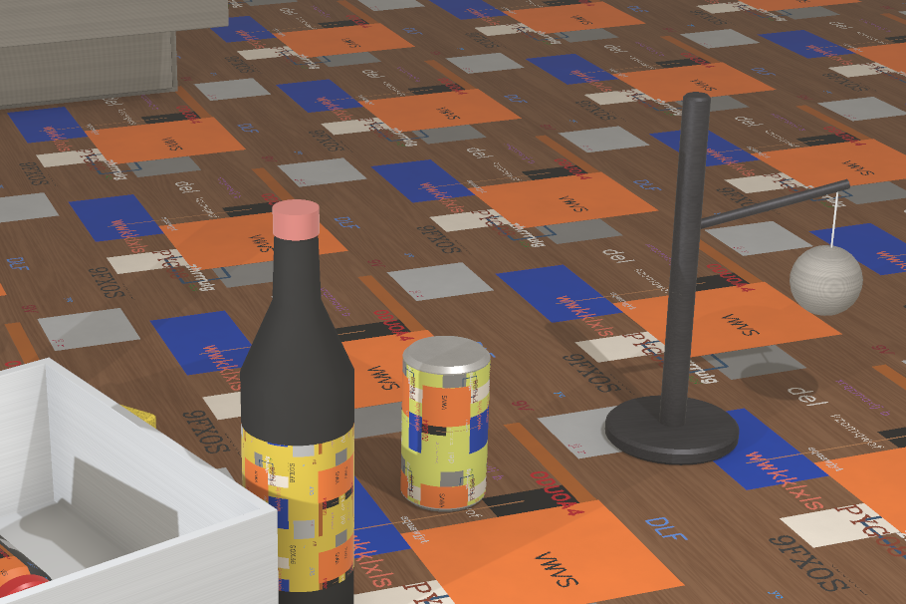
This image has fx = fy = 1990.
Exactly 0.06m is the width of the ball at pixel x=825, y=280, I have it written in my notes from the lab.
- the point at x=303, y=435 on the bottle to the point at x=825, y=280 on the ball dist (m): 0.55
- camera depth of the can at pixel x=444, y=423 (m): 1.61
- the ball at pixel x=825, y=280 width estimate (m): 0.06
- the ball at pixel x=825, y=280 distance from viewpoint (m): 1.69
